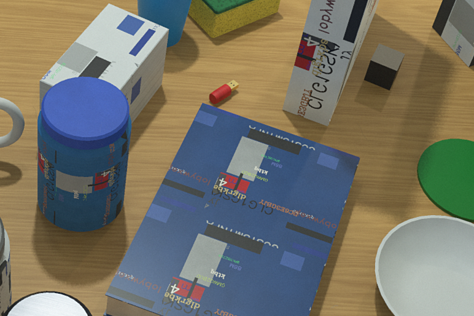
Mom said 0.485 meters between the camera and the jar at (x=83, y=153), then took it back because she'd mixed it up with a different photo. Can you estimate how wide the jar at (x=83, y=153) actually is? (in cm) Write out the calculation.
Depth ~ 82.7 cm
Opposite edges: (37, 154), (128, 154)
Size in pixels = 128 - 37 = 91 px
Focal length ~ 990 px
Real size = depth * size in pixels / focal length = 82.7 * 91 / 990 = 7.6 cm
